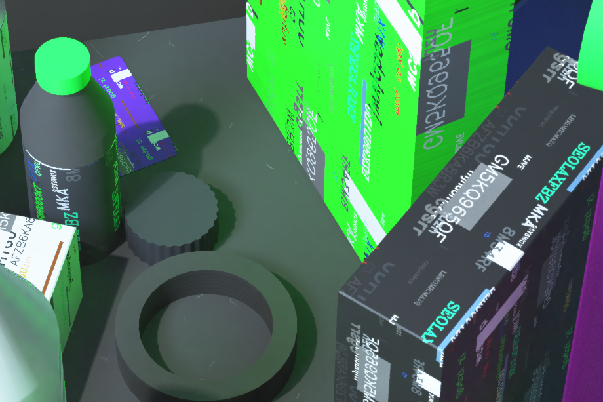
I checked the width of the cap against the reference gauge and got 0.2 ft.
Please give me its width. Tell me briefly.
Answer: 0.2 ft, as you mentioned.
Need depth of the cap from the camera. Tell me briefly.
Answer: 5.8 ft from the camera.
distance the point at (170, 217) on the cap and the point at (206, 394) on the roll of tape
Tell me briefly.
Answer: Straight line: 0.5 ft.
